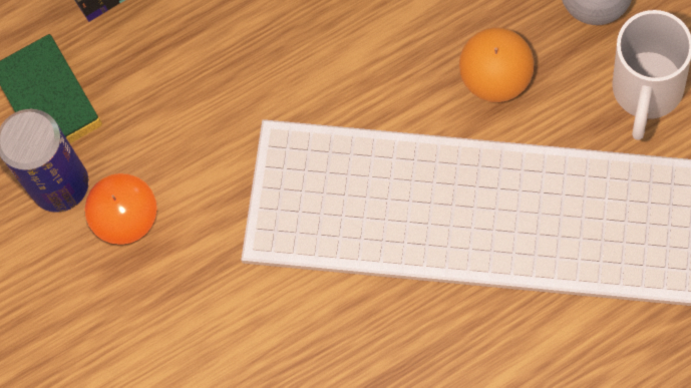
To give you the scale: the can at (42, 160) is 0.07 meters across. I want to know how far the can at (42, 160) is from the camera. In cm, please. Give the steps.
True span = 7.0 cm, as given
Edge pixels: (17, 177), (69, 143)
Span in pixels = √((69 − 17)² + (177 − 143)²) = 62 px
Focal length ≈ 2110 px
Depth = focal length × true span ÷ span in pixels = 2110 × 7.0 ÷ 62 = 238.2 cm
